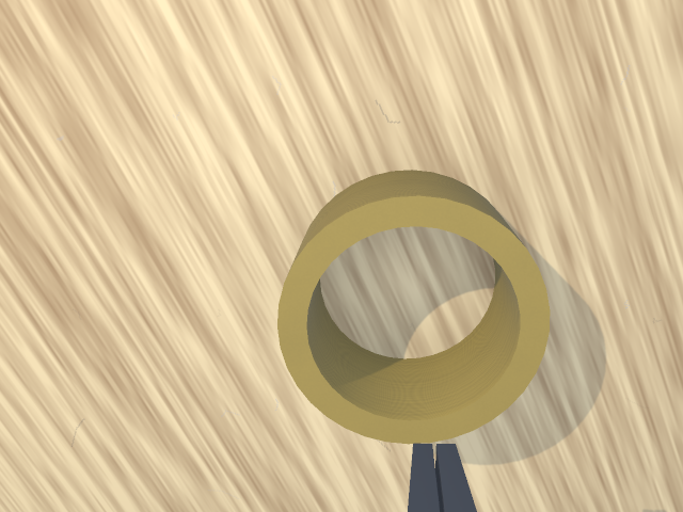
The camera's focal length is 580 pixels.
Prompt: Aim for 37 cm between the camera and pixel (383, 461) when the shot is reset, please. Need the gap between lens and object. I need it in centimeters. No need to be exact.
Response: 28

